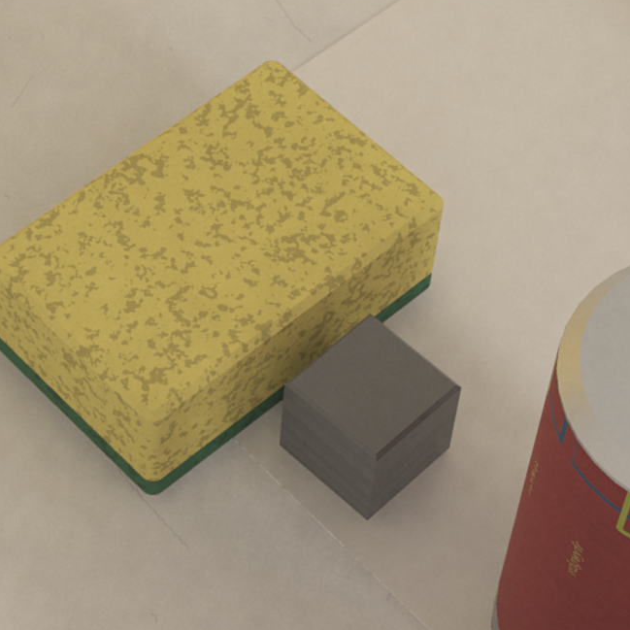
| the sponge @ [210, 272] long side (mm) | 109 |
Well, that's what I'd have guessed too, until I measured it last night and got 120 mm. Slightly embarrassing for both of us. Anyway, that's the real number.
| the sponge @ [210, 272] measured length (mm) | 120 |
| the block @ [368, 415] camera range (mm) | 637 |
